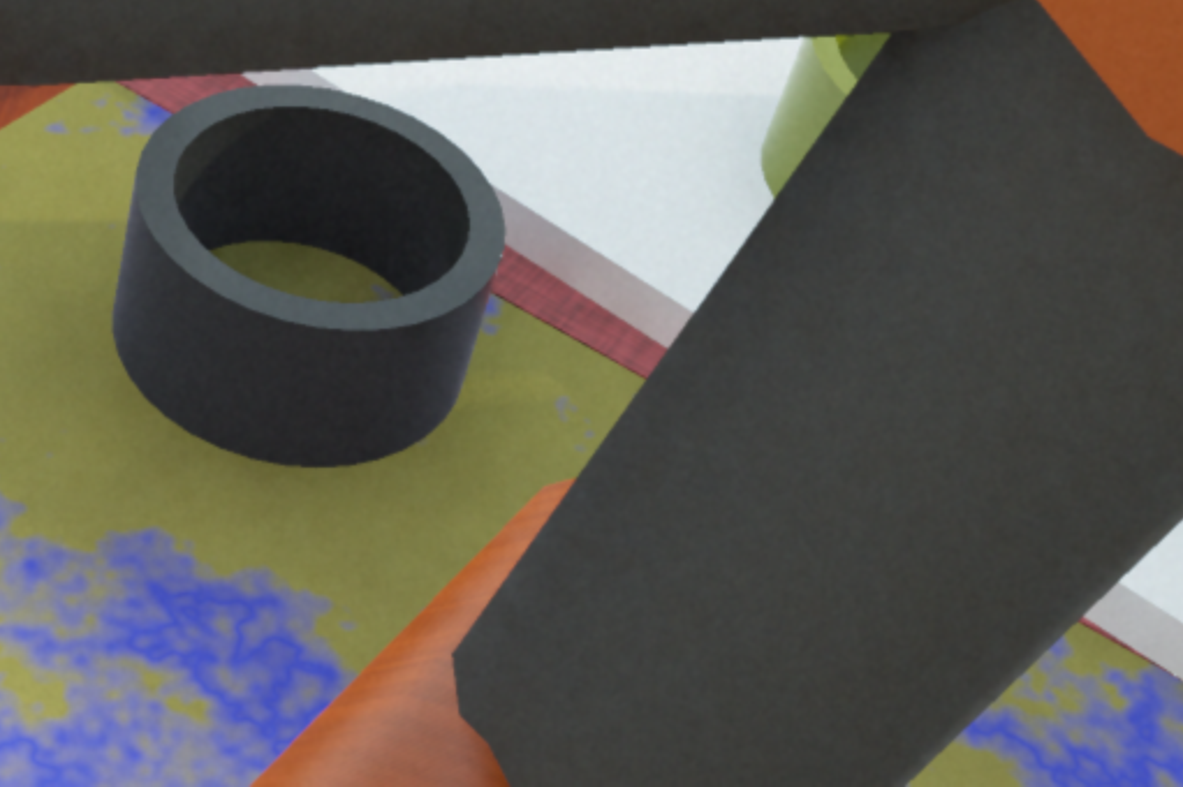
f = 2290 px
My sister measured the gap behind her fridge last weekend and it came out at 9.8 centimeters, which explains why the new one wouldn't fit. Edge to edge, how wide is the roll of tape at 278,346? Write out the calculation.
Depth ≈ 57.0 cm
Edges: (127, 222), (477, 329)
Span in the image = √((477 - 127)² + (329 - 222)²) = 366 px
Real span = depth · span in the image / focal length = 57.0 · 366 / 2290 = 9.1 cm
